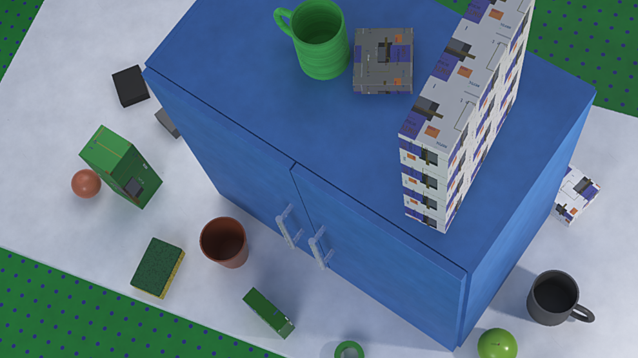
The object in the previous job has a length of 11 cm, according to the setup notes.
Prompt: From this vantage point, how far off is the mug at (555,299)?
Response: approximately 157.4 cm

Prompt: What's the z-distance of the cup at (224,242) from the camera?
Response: approximately 167.7 cm

